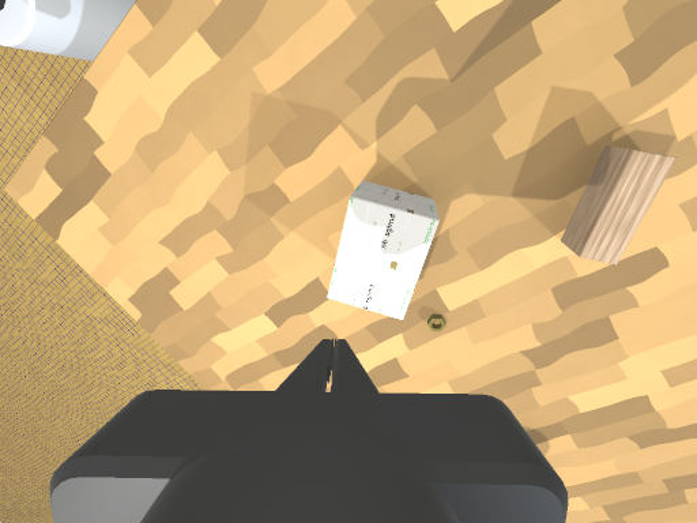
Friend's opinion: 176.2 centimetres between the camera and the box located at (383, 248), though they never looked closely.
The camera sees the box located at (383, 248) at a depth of 25.3 centimetres.
